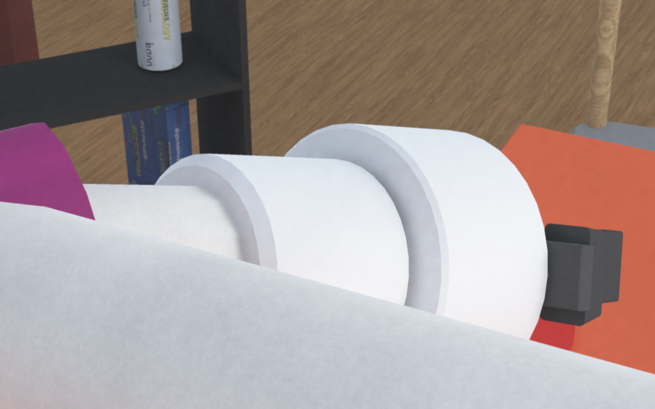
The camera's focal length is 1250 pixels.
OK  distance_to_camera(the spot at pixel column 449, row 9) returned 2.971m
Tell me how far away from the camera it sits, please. That's 2.971m.
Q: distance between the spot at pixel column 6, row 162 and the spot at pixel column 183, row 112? 1.149m
